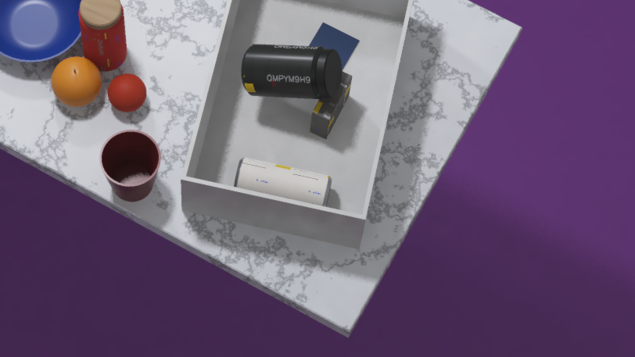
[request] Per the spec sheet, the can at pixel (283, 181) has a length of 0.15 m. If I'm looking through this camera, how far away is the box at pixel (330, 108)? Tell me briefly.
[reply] 3.15 m.
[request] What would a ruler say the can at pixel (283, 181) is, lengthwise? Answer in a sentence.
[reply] That's given as 0.15 m.
